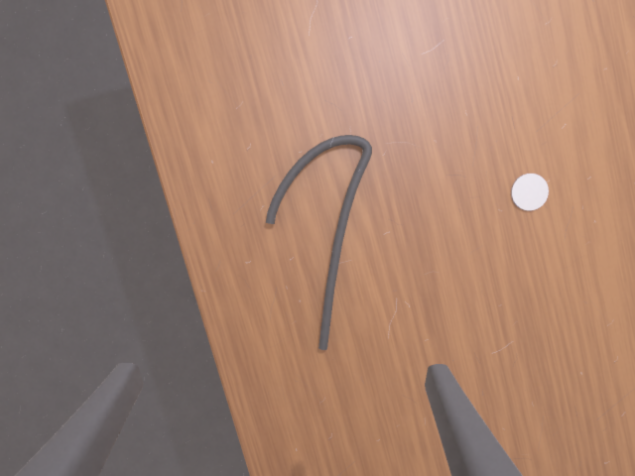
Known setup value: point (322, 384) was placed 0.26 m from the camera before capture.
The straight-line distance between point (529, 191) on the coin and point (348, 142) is 0.12 m.
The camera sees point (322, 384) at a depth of 0.26 m.
